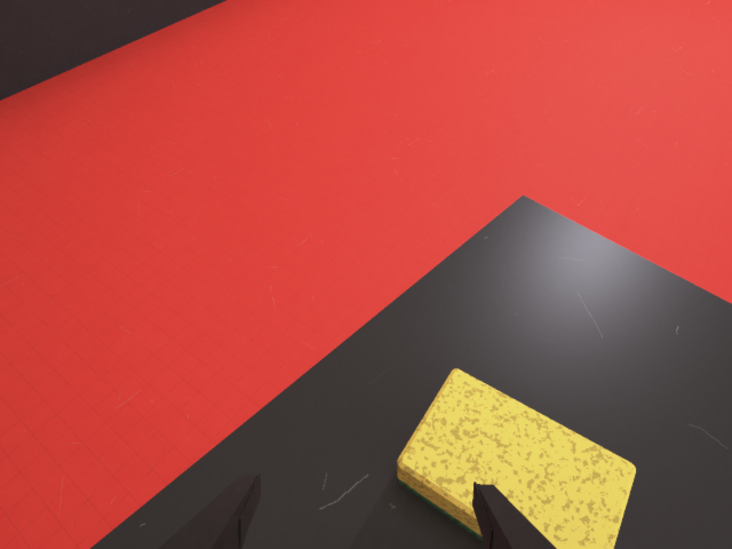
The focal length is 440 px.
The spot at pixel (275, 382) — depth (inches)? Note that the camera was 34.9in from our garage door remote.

About 10.6in.

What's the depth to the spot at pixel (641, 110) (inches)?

About 17.2in.

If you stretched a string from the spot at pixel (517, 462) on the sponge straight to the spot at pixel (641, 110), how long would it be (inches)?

About 15.7in.

